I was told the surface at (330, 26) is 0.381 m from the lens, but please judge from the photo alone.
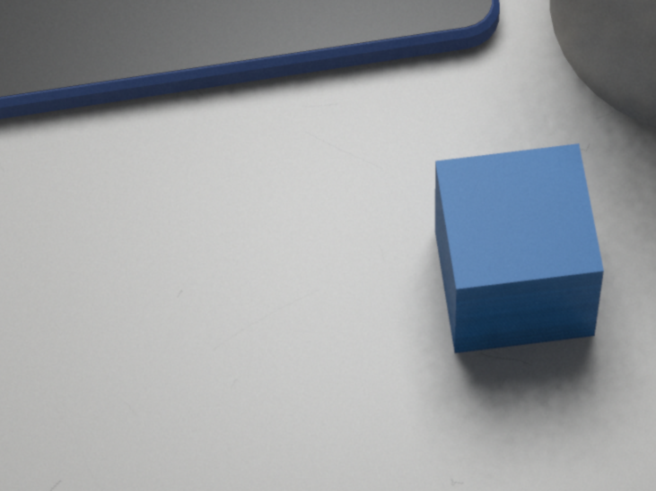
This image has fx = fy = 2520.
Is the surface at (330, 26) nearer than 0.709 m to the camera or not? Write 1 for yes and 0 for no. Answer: 1
